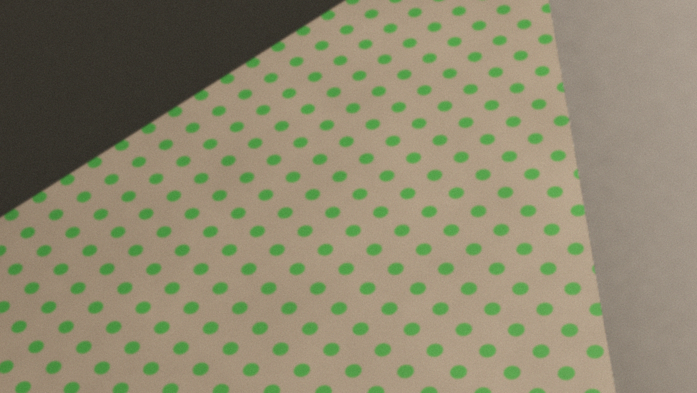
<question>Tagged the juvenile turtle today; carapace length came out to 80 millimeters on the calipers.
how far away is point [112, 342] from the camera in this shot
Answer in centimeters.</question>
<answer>94.7 centimeters</answer>
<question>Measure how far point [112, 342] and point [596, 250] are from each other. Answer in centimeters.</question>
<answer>68 centimeters</answer>
